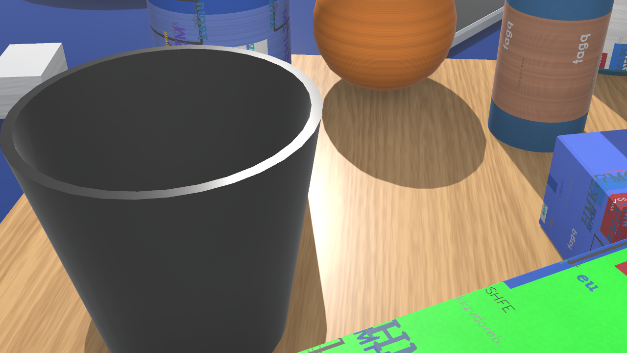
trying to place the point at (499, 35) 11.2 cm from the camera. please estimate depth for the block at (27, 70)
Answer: 33.5 cm
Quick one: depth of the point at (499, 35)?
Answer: 41.7 cm
